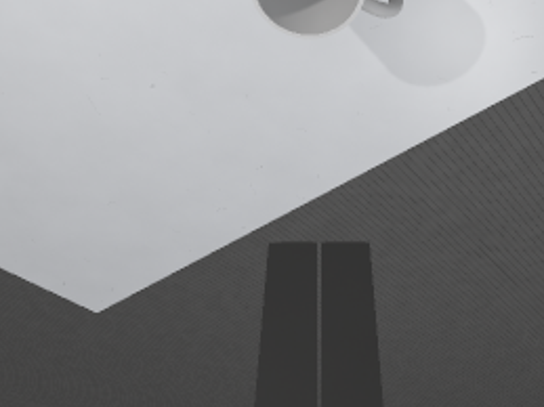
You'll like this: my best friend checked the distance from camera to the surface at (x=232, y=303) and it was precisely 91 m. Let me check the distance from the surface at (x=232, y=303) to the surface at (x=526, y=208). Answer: ~1.427 m
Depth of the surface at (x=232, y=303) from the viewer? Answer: I think there's been a mix-up: it looks like 2.647 m, not 91 m.
